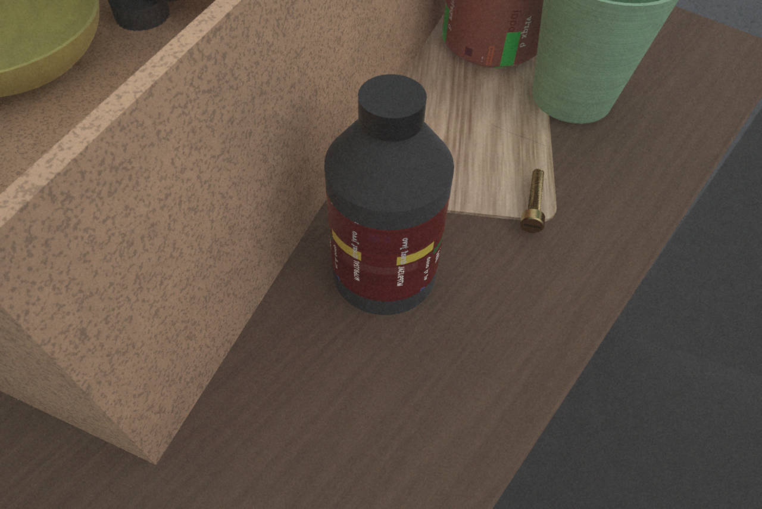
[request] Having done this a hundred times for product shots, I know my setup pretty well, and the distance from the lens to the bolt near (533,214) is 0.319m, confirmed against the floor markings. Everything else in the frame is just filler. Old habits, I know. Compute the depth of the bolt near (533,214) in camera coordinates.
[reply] 0.319m
